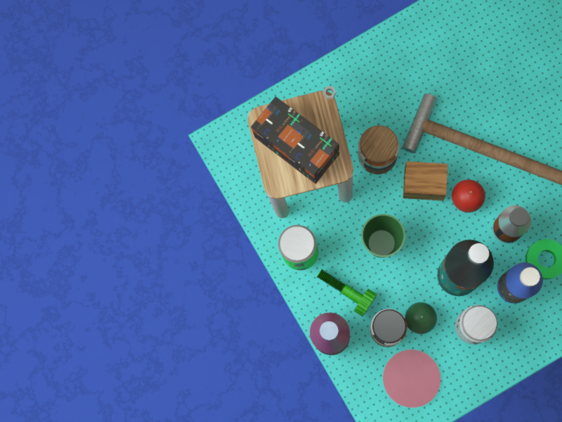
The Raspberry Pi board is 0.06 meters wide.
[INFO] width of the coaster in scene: 0.1 meters
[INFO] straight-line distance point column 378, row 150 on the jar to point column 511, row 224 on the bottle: 0.26 meters
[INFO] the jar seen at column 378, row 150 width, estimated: 0.07 meters
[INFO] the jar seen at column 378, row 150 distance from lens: 1.77 meters
